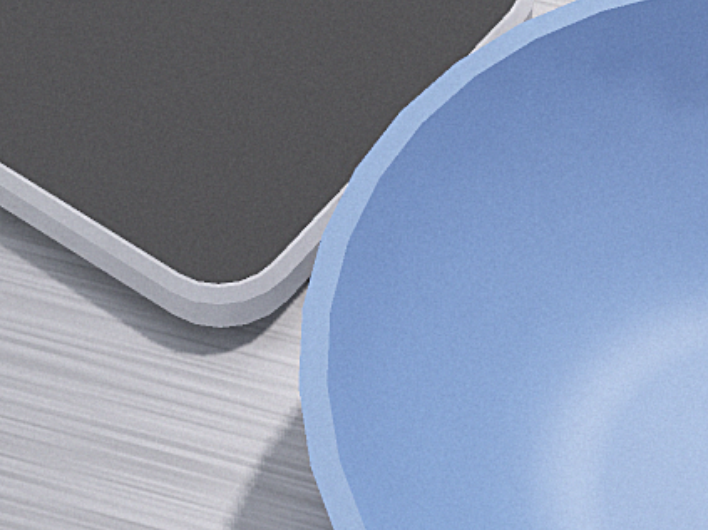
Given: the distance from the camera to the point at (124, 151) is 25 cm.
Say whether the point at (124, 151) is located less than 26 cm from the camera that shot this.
Yep

